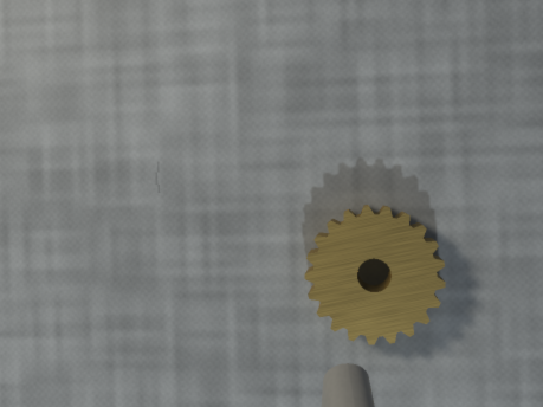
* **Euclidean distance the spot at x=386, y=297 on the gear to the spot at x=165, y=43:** 118 millimetres.
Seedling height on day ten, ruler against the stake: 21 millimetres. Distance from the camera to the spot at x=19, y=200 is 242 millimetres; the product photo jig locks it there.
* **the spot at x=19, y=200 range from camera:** 242 millimetres.
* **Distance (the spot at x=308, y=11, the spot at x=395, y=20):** 30 millimetres.
